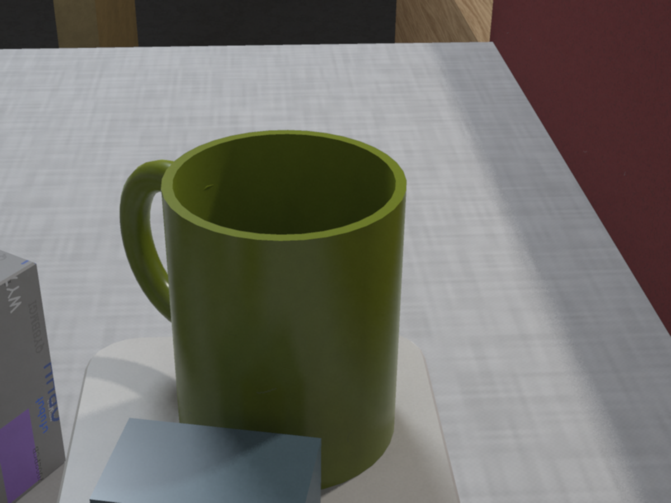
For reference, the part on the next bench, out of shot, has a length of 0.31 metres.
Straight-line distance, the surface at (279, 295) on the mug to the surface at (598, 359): 0.28 metres.
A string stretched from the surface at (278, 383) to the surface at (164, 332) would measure 0.25 metres.
